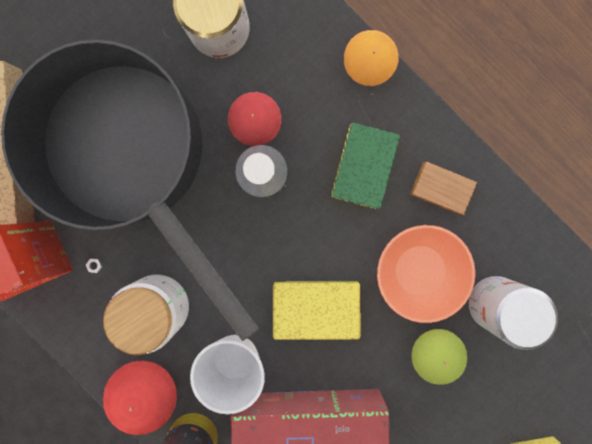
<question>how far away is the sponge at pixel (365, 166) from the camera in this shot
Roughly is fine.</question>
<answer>0.81 m</answer>
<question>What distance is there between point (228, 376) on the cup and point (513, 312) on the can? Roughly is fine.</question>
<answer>0.35 m</answer>
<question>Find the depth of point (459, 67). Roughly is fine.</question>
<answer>1.76 m</answer>
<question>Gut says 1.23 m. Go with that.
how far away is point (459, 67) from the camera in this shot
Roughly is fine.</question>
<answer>1.76 m</answer>
